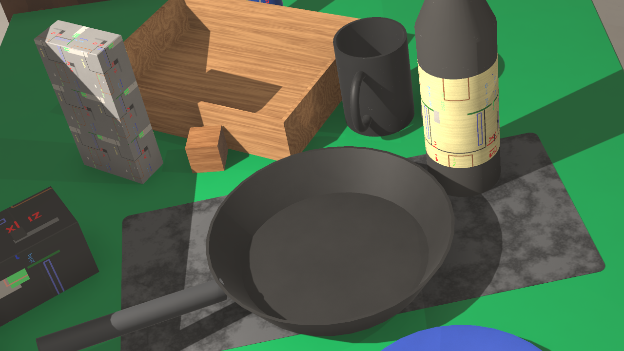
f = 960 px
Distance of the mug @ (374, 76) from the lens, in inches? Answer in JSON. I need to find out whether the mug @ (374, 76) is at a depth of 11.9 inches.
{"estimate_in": 40.5}
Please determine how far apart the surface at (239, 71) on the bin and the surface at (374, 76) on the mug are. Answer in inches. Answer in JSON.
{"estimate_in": 9.7}
